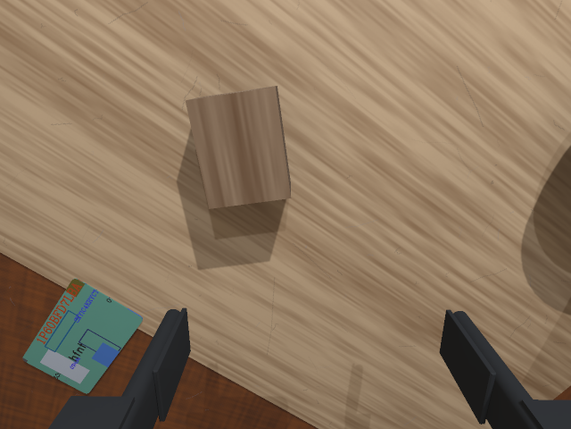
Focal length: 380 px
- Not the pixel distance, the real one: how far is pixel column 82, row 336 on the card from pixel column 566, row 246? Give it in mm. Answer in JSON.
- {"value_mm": 333}
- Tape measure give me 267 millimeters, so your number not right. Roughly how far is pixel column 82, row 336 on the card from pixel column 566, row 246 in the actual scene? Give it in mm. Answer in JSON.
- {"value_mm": 267}
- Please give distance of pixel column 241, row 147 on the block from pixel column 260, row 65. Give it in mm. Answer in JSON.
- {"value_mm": 41}
